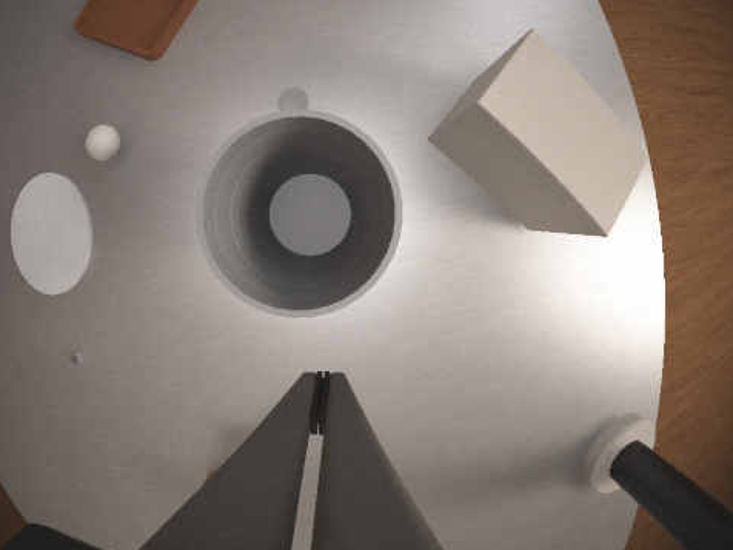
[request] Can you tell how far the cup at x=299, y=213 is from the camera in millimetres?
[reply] 223 millimeters
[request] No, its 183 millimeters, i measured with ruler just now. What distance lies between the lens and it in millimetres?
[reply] 183 millimeters
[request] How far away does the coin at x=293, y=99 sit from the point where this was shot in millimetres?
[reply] 175 millimeters
